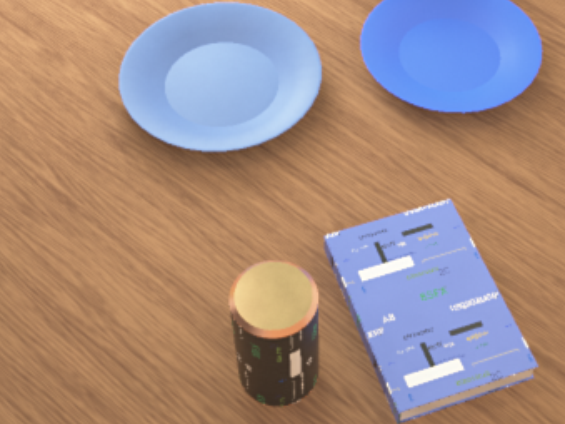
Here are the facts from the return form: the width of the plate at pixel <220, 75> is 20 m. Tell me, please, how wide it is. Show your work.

20 m can't be right, so I'll go by the picture.
Distance ~ 104.4 cm
Opposite edges: (120, 89), (320, 64)
Size in pixels = sqrt((320 - 120)**2 + (89 - 64)**2) = 202 px
Focal length ~ 1050 px
Actual size = distance * size in pixels / focal length = 104.4 * 202 / 1050 = 20.1 cm
